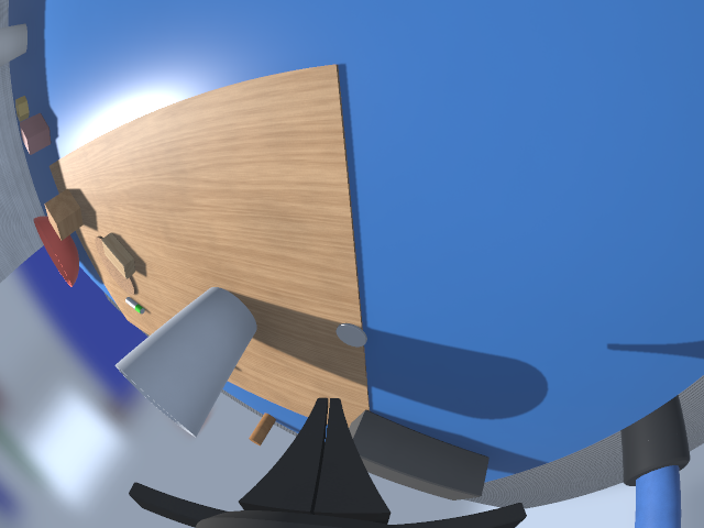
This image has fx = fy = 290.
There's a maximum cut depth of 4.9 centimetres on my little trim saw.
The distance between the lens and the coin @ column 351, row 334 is 18.4 centimetres.
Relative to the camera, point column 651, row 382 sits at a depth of 11.3 centimetres.
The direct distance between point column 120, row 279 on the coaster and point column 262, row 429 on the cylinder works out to 30.5 centimetres.
